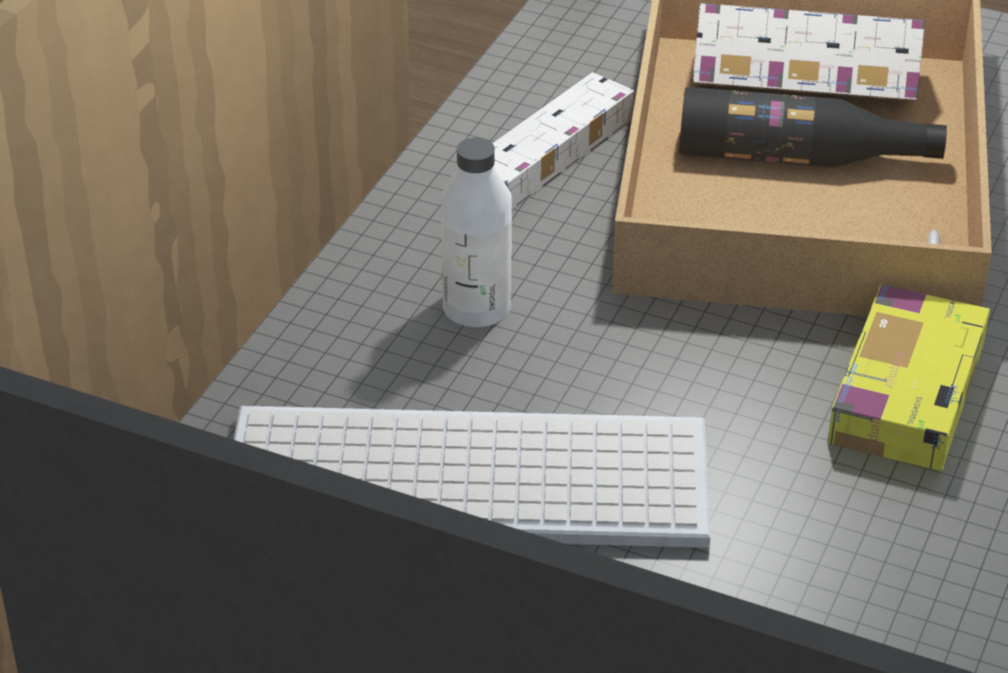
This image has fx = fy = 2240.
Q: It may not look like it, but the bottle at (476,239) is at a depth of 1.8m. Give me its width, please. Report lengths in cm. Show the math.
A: Distance from the camera = 180.0 cm (given)
Endpoints: (441, 232), (510, 232)
Span in pixels = 510 - 441 = 69 px
Real span = distance from the camera × span in pixels / focal length = 180.0 × 69 / 2240 = 5.5 cm
